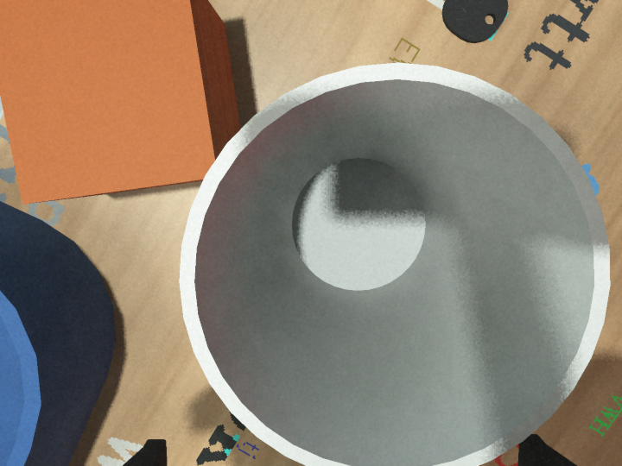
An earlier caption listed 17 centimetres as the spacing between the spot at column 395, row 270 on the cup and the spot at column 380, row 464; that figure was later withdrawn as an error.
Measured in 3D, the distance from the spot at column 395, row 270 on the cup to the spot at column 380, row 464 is 11 centimetres.
